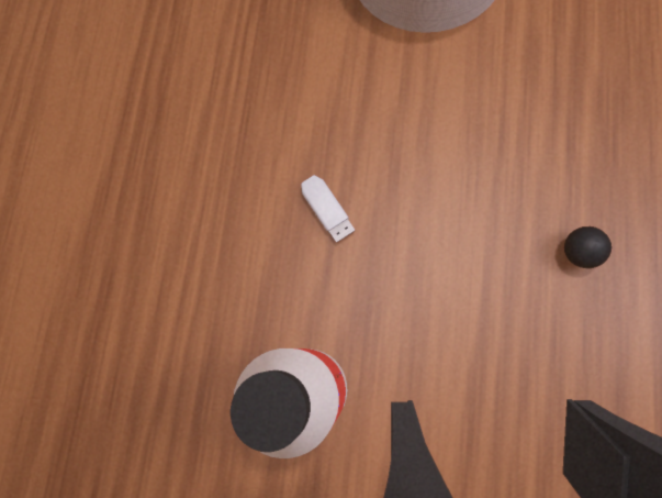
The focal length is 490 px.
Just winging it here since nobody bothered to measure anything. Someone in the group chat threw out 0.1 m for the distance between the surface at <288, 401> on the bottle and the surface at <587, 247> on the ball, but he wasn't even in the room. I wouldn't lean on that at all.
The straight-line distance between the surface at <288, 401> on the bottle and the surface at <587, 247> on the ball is 0.19 m.
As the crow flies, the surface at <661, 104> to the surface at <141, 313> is 0.36 m.
